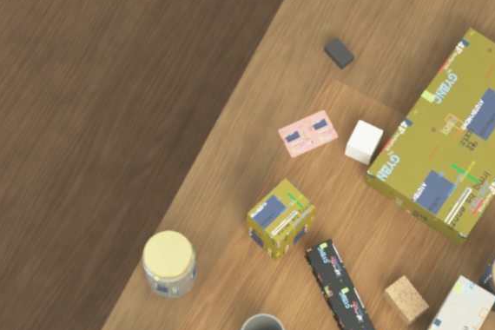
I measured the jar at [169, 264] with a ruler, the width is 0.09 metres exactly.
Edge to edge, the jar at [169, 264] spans 0.09 metres.
